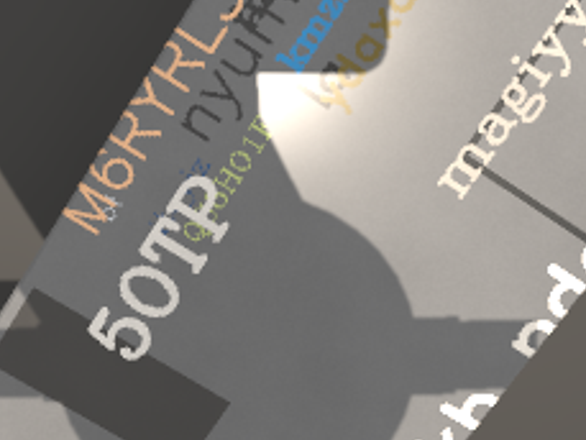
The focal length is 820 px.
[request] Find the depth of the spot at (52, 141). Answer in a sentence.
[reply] The depth of the spot at (52, 141) is 204 millimetres.
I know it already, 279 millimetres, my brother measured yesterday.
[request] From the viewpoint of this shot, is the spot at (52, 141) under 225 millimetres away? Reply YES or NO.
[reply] NO.
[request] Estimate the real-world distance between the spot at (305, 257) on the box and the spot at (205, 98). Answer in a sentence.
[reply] Going straight from the spot at (305, 257) on the box to the spot at (205, 98) covers 56 millimetres.
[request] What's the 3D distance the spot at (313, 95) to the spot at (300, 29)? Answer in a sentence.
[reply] The straight-line distance between the spot at (313, 95) and the spot at (300, 29) is 19 millimetres.
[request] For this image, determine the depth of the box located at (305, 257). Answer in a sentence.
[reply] The box located at (305, 257) has a depth from the camera of 248 millimetres.
